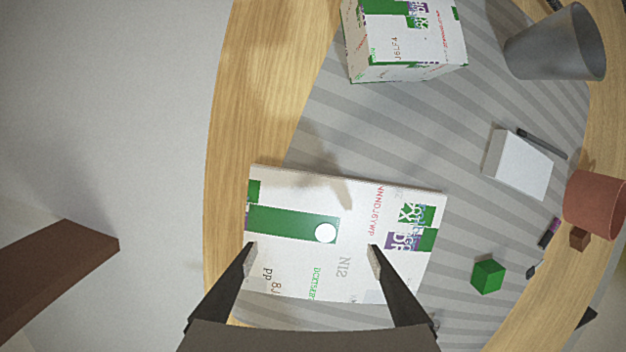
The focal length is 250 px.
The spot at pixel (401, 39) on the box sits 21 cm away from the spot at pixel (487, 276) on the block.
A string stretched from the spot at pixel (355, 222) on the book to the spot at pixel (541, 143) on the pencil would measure 21 cm.
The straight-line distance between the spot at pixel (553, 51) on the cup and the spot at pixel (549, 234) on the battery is 20 cm.
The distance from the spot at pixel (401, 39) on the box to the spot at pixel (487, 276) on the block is 21 cm.
